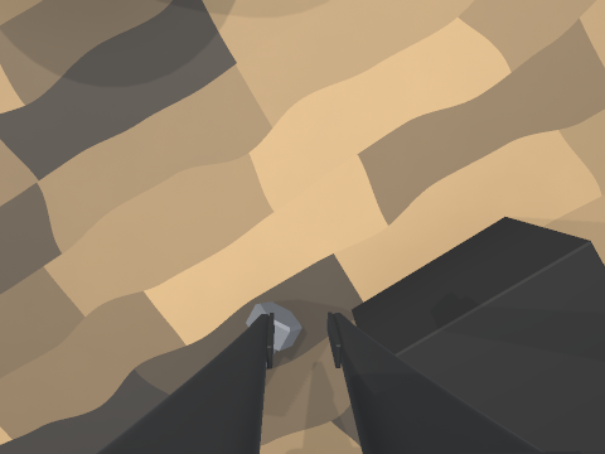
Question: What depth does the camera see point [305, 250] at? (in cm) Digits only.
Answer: 22.1

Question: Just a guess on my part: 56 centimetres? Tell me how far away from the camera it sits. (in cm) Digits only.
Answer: 22.1

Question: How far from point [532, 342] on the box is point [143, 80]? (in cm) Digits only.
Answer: 22.1

